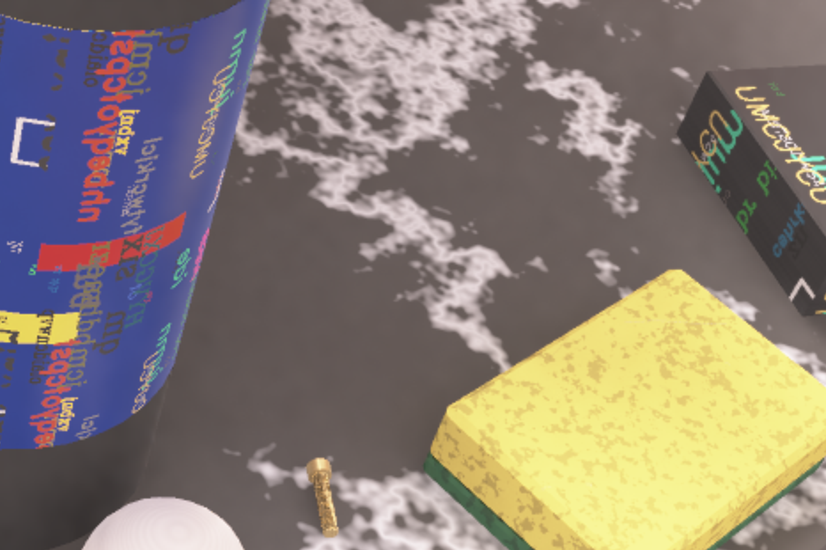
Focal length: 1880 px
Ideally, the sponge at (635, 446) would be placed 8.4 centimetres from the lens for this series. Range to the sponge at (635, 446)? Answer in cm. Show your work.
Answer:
Actual span ≈ 6.9 cm
Opposite edges: (557, 339), (720, 545)
Span in the image = √((720 − 557)² + (545 − 339)²) = 263 px
Distance from the camera = focal length × actual span / span in the image = 1880 × 6.9 / 263 = 49.3 cm
